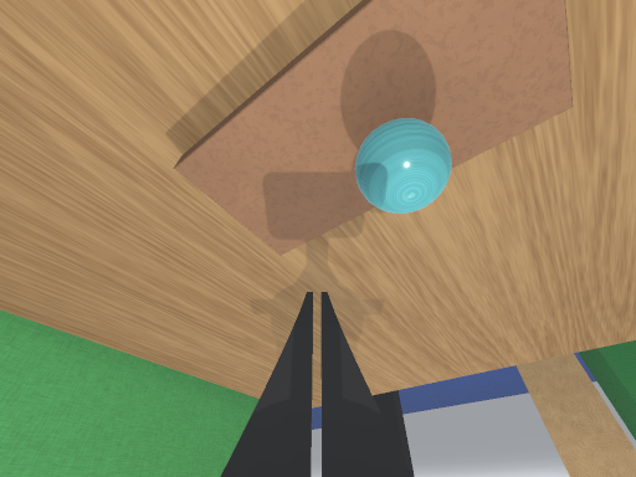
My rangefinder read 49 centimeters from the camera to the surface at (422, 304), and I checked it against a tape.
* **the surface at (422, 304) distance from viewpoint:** 49 centimeters
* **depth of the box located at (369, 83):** 21.7 centimeters
